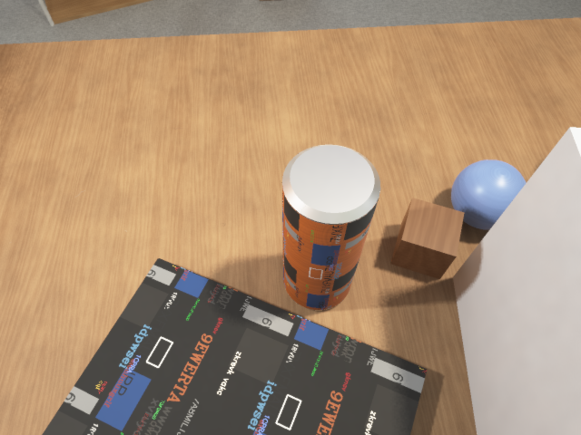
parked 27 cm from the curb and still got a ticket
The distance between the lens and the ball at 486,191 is 33.3 cm.
